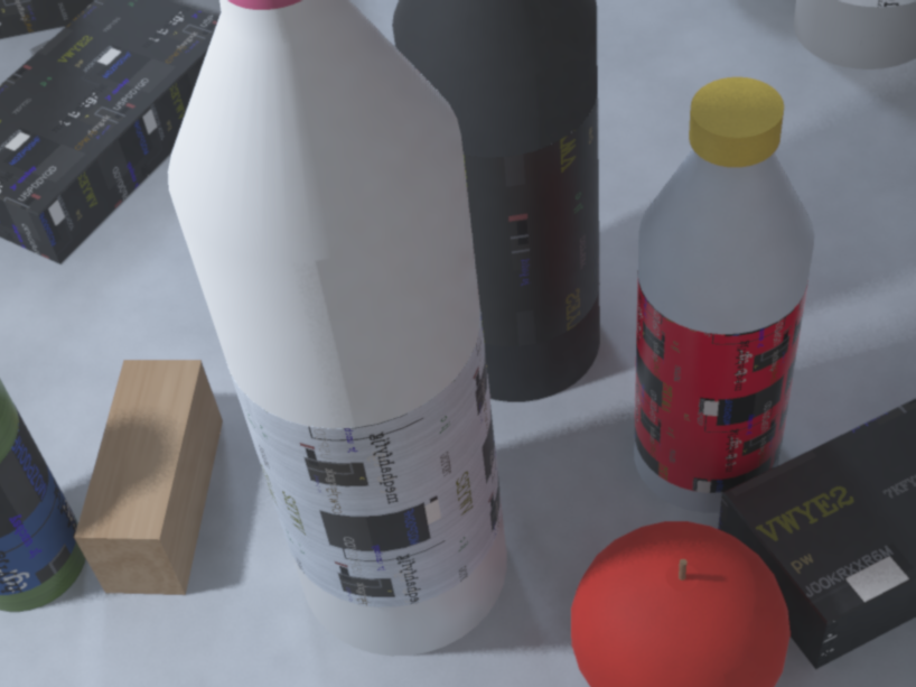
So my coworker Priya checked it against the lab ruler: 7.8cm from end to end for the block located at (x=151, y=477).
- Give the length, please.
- 7.8cm
